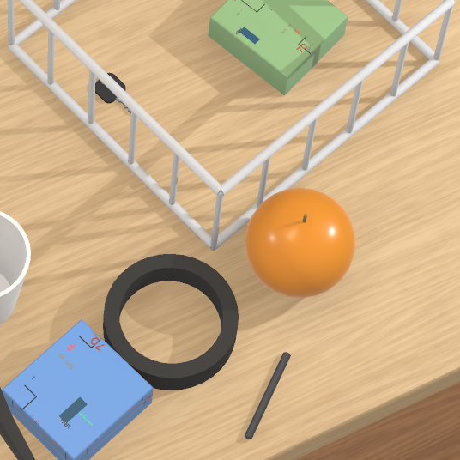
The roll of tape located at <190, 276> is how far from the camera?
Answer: 2.16 metres
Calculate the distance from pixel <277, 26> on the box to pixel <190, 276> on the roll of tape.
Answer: 0.22 metres
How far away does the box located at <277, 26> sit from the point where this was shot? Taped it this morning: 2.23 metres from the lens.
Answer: 2.23 metres
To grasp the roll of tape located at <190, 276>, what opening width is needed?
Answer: 0.1 metres
